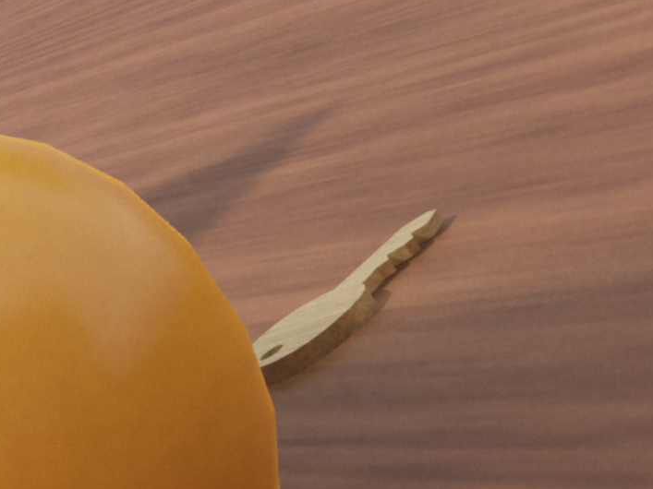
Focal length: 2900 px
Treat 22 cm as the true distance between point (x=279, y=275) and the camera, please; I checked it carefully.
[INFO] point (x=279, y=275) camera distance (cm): 22
